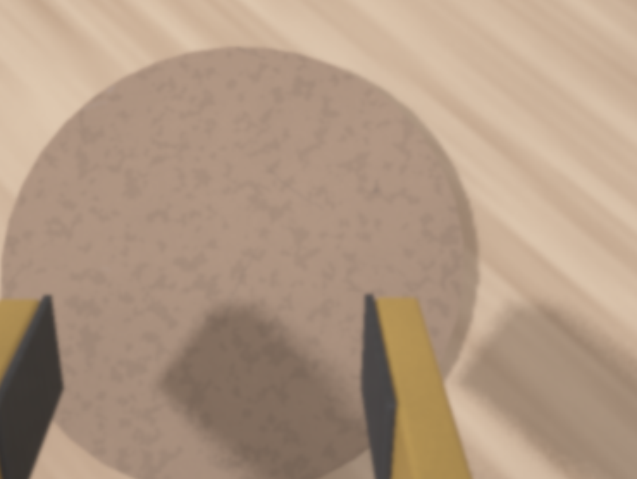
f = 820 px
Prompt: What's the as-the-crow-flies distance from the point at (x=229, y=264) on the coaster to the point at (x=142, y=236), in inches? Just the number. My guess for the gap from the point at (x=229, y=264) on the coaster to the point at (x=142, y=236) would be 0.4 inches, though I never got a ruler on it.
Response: 0.7

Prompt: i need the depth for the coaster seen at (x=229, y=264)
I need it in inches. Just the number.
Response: 6

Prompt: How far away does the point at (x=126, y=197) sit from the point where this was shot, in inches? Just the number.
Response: 6.2

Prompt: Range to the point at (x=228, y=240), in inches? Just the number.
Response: 6.1

